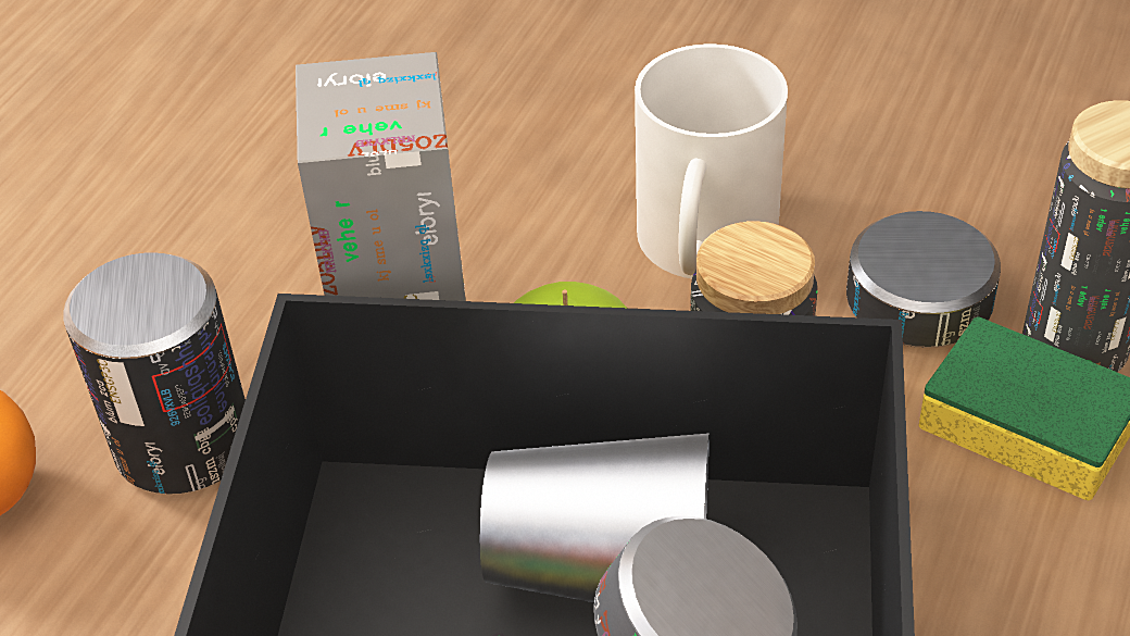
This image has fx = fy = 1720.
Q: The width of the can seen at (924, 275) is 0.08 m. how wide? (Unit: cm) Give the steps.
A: Real span = 8.0 cm, as given
Answer: 8.0 cm
